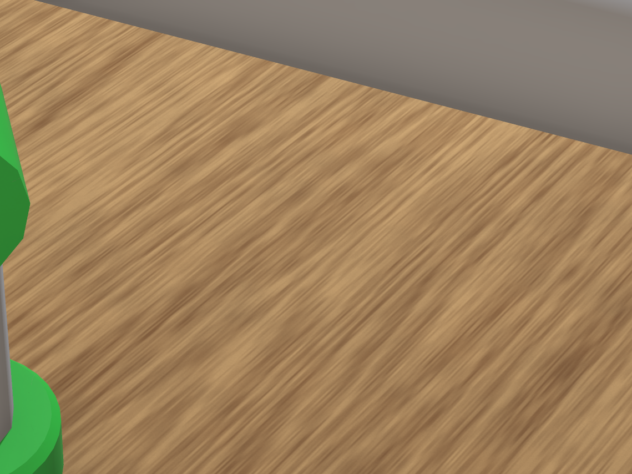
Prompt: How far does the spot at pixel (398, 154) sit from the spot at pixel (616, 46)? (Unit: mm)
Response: Approximately 466 millimeters.

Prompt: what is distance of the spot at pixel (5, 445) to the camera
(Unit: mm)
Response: The spot at pixel (5, 445) sits about 808 millimeters away.

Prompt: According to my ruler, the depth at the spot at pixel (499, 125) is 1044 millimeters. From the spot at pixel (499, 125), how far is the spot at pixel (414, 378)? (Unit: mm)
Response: It comes to 219 millimeters.

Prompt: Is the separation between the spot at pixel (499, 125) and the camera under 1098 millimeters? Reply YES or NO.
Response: YES

